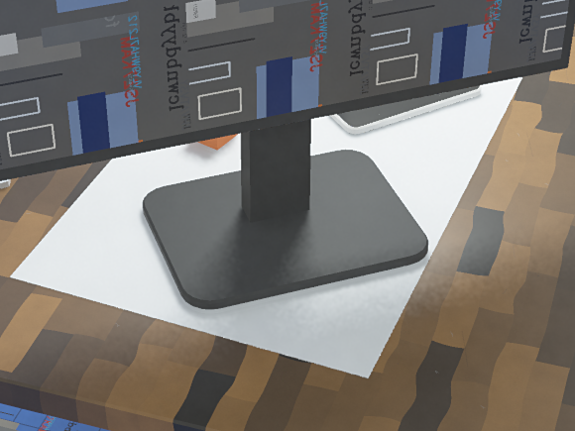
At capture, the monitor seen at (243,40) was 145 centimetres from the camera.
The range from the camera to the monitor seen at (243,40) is 145 centimetres.
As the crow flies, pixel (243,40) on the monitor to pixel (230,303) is 28 centimetres.
